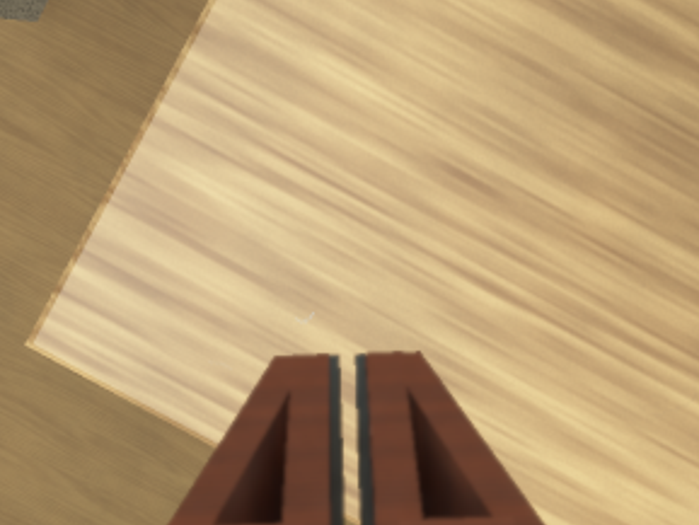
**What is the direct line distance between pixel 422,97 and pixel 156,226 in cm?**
about 7.6 centimetres

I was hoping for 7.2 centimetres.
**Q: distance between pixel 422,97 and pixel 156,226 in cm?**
about 7.6 centimetres

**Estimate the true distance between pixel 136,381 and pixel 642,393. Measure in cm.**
about 13.2 centimetres

